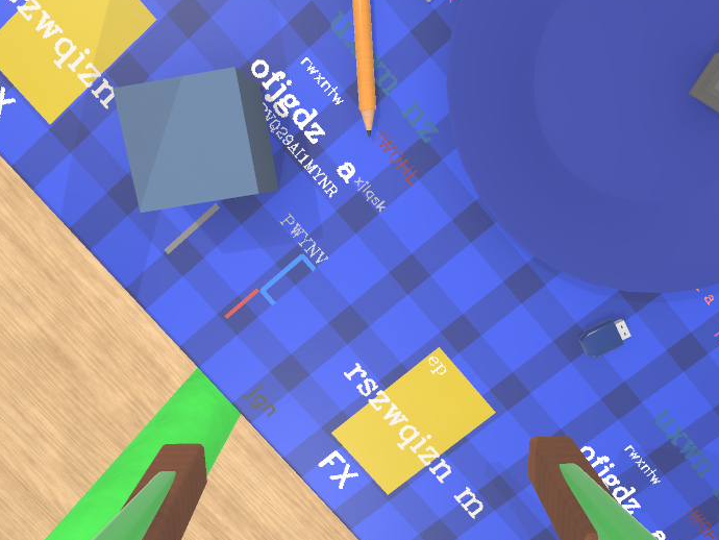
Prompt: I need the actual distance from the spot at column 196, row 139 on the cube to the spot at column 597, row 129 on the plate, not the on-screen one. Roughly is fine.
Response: approx. 0.23 m

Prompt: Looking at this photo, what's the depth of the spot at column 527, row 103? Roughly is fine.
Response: approx. 0.33 m

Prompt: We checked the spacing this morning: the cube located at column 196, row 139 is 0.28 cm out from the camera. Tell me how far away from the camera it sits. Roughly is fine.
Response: 0.28 cm can't be right. It looks like about 0.28 m.

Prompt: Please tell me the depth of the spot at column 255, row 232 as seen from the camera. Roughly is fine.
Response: approx. 0.35 m

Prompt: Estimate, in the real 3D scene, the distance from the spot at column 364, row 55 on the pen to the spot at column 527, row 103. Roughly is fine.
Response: approx. 0.1 m

